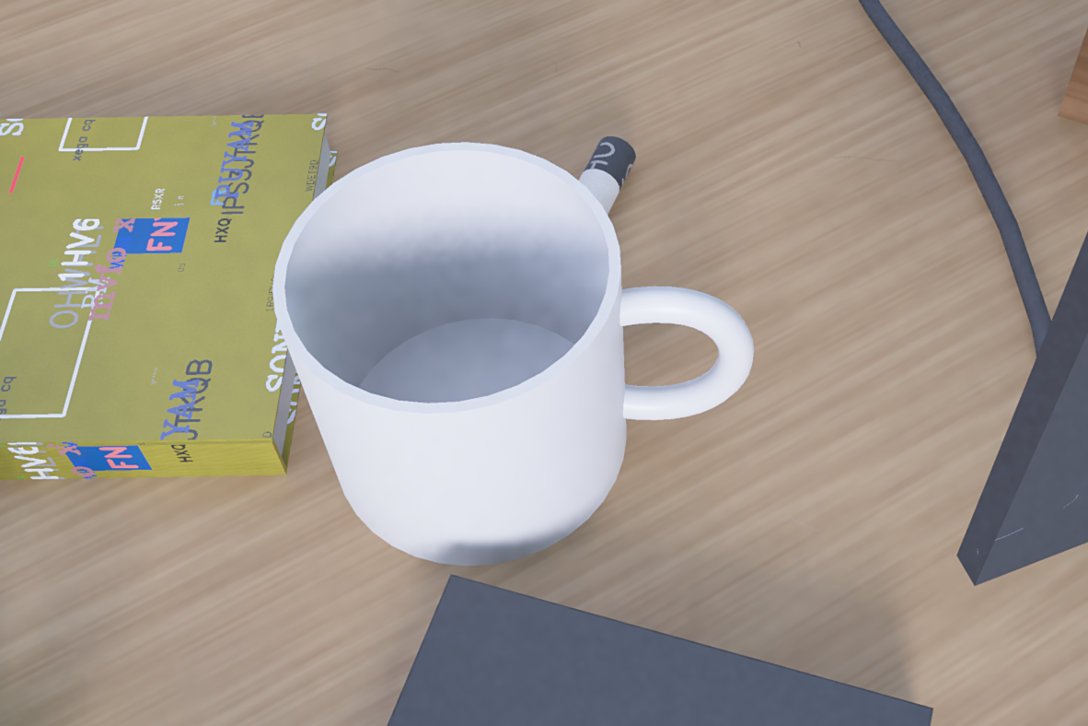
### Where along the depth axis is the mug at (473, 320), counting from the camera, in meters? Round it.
About 0.44 m.

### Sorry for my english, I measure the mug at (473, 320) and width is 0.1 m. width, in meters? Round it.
No need to estimate: it's 0.1 m.

